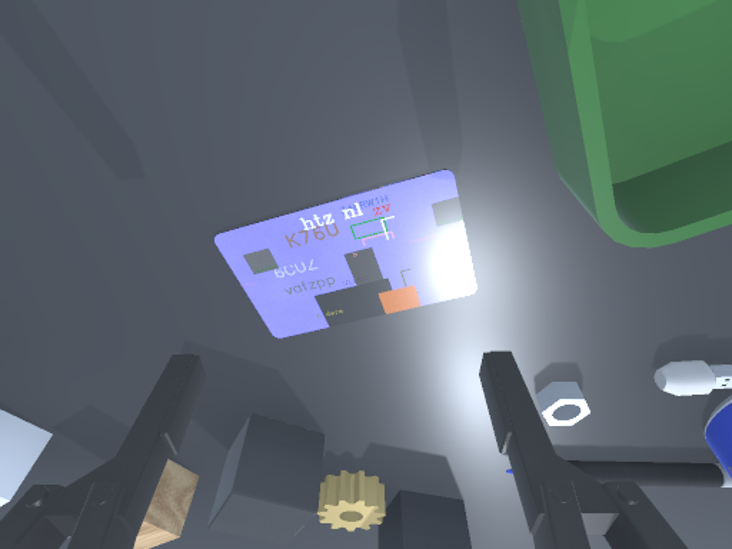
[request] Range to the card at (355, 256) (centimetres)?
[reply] 15.8 cm.
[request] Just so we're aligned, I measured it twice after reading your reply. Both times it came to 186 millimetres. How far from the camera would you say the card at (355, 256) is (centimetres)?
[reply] 18.6 cm.
